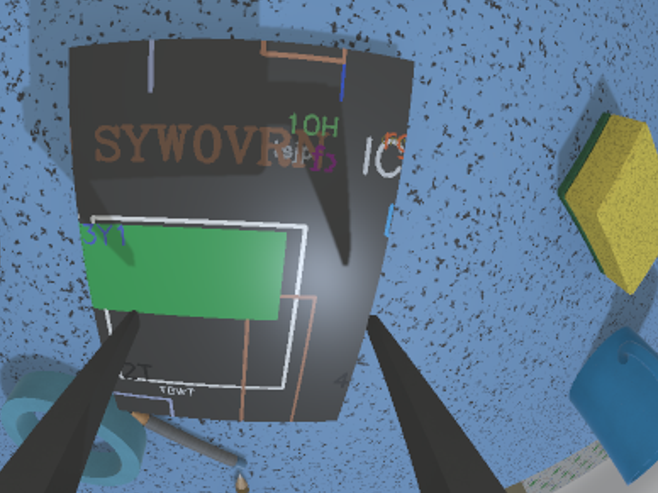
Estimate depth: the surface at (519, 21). 13 cm
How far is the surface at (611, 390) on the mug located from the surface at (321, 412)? 24.8 cm
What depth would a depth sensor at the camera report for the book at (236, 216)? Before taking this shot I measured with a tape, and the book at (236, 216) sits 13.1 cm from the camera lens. 13.1 cm
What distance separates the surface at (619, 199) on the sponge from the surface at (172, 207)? 20.9 cm
